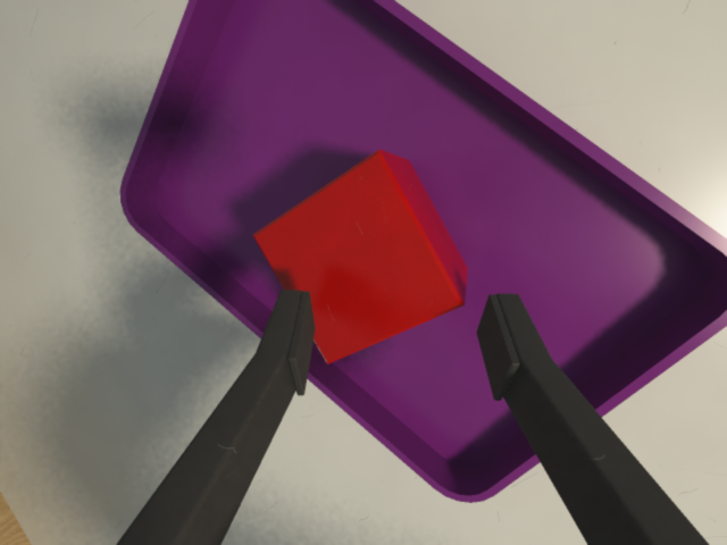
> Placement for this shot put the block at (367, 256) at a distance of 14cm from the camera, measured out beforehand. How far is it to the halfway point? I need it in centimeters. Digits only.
7
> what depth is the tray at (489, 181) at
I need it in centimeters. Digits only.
18
